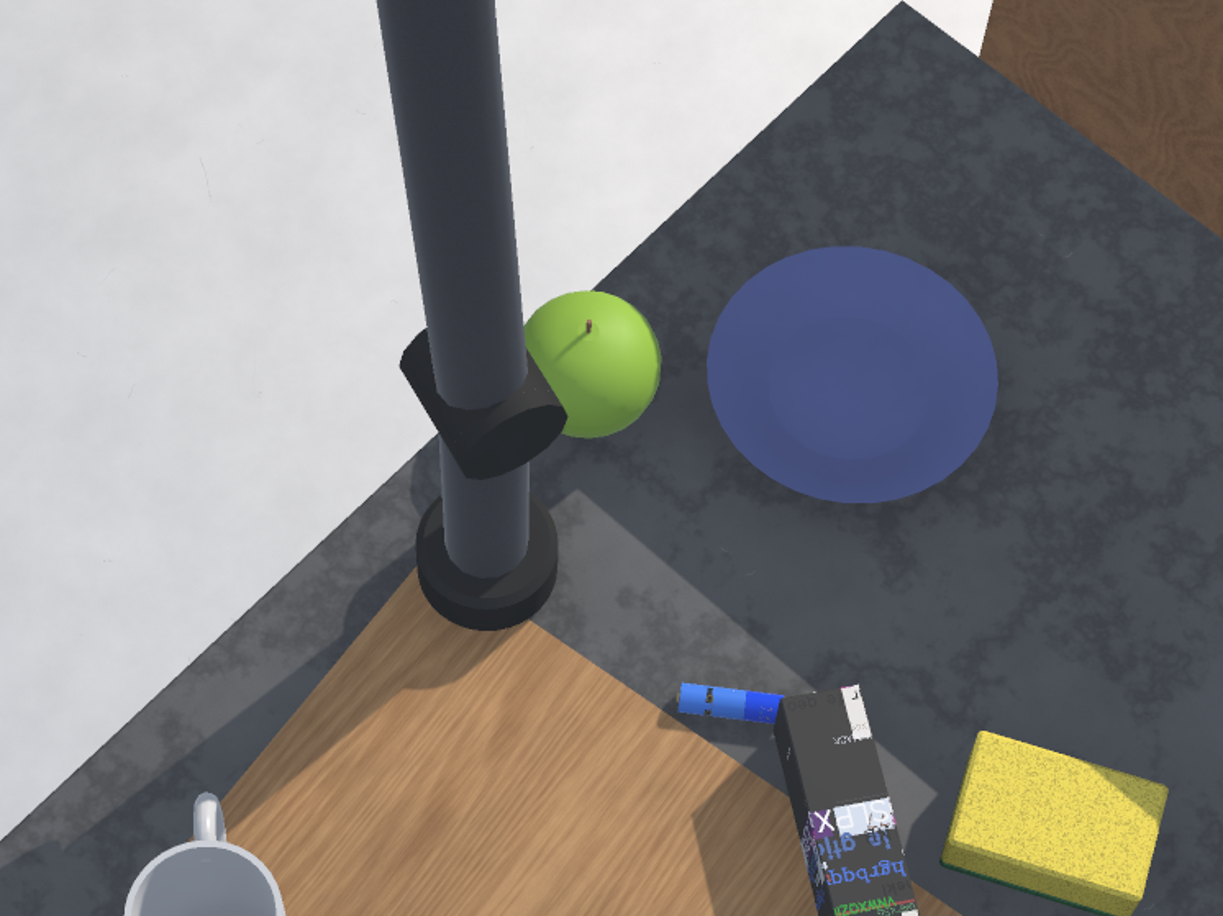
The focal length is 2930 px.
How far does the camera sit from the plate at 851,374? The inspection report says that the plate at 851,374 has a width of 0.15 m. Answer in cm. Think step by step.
Real size = 15.0 cm, as given
Endpoints: (707, 374), (995, 374)
Size in the image = 995 - 707 = 288 px
Distance from the camera = focal length · real size / size in the image = 2930 · 15.0 / 288 = 152.6 cm
